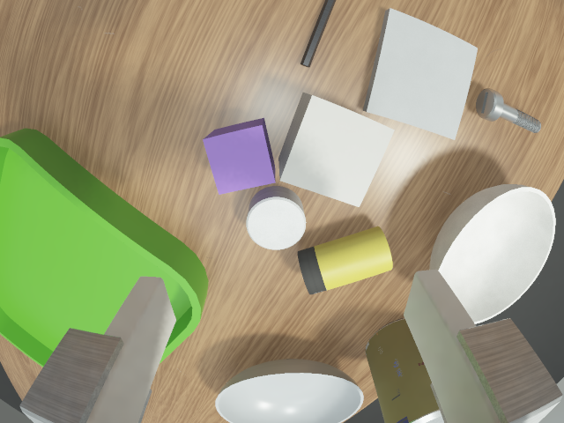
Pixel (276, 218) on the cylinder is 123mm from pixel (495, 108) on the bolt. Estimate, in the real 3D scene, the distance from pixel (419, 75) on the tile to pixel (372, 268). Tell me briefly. I get 96mm.
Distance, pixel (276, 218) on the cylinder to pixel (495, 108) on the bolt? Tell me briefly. I'll go with the given 123mm.
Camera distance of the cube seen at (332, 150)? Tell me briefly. The camera is 103mm from the cube seen at (332, 150).
